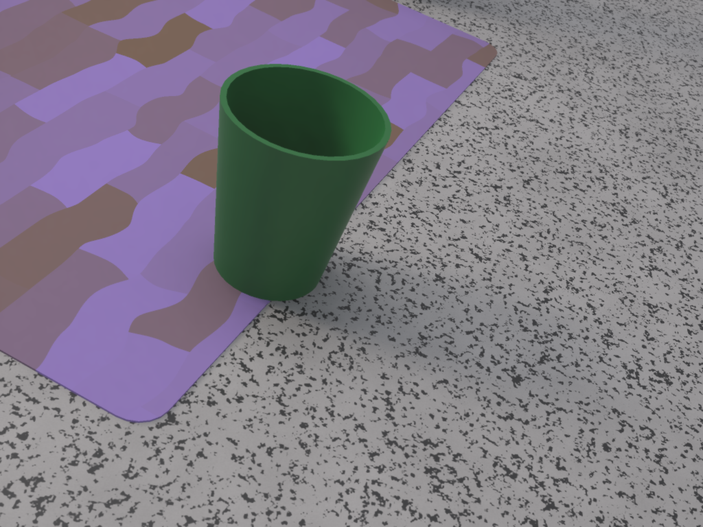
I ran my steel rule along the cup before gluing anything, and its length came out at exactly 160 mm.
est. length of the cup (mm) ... 160
